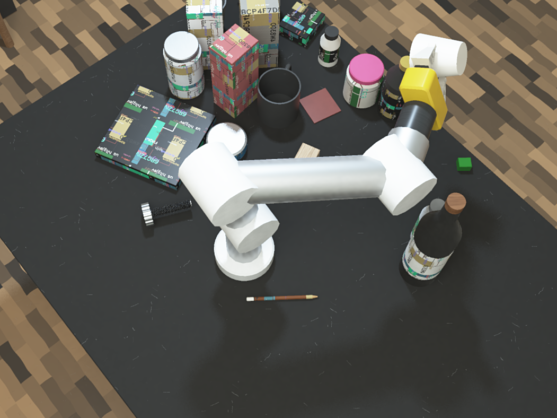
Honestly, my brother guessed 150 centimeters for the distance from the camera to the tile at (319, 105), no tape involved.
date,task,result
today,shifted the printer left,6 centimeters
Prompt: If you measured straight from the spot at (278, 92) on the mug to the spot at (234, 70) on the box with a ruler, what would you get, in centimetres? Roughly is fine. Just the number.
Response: 19

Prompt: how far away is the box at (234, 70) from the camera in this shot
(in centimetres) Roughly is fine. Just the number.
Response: 142

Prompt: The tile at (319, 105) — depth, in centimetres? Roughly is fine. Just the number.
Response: 159

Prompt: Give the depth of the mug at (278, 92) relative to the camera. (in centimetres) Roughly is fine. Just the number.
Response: 159

